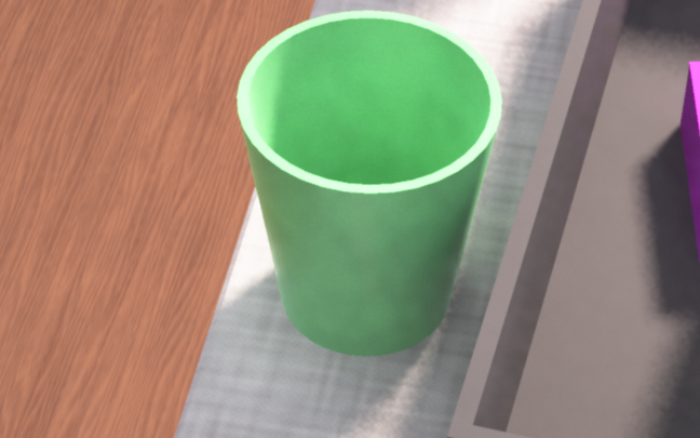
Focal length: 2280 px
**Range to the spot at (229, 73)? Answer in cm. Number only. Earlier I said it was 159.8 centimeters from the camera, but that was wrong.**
207.5

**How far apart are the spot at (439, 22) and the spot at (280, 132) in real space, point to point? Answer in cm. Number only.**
13.2

